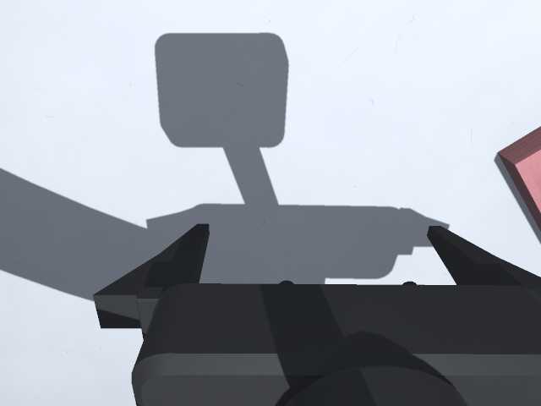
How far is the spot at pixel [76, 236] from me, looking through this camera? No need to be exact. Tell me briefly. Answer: The spot at pixel [76, 236] sits about 20 centimeters away.
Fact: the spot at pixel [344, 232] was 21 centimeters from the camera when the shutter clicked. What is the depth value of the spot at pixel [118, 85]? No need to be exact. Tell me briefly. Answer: 17 centimeters from the camera.
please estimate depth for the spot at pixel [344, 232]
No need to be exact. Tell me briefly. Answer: Based on your figure, 21 centimeters.
